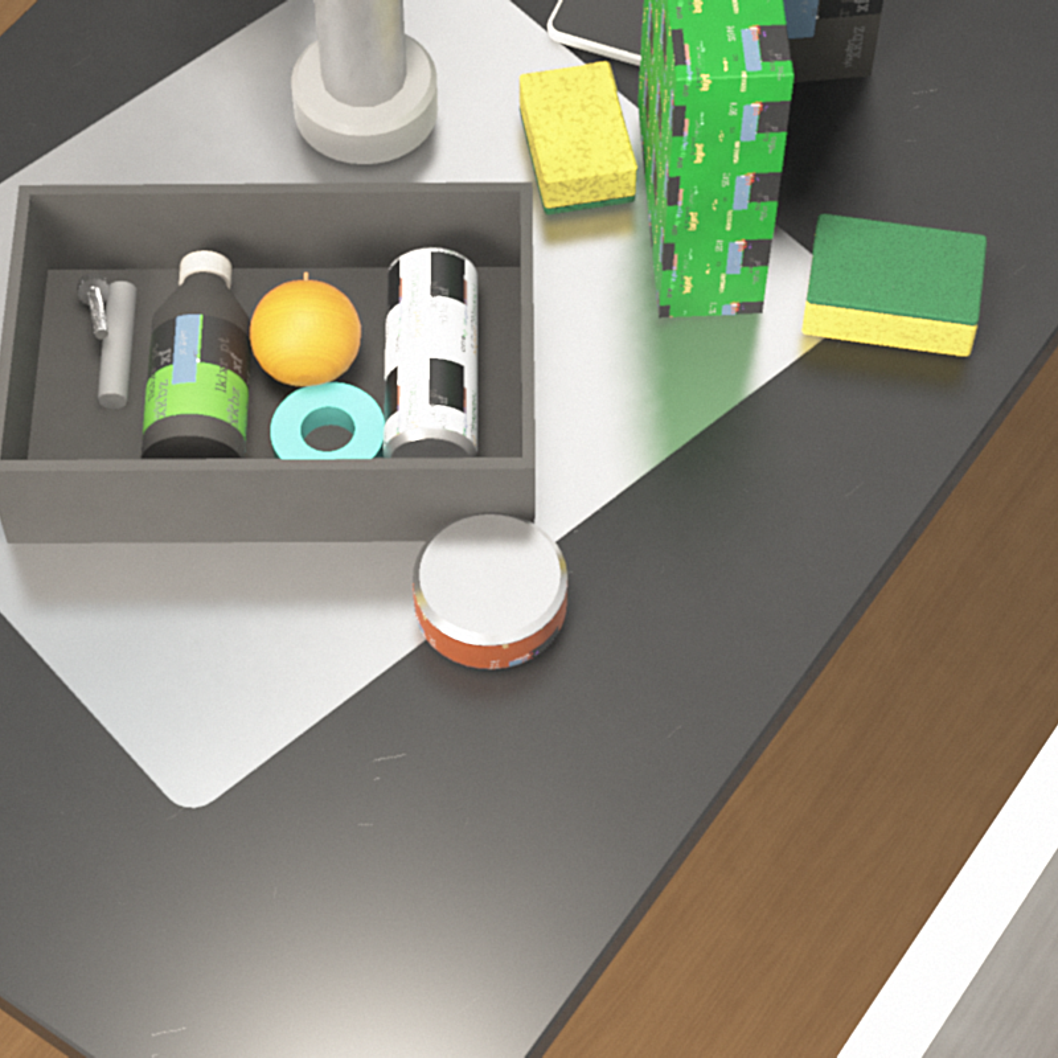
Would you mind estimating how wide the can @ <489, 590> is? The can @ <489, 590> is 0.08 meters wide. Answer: 0.08 meters
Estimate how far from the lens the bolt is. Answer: approx. 1.53 meters
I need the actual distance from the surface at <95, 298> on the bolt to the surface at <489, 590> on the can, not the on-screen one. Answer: approx. 0.3 meters
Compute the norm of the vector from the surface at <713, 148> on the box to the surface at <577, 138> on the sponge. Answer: approx. 0.17 meters
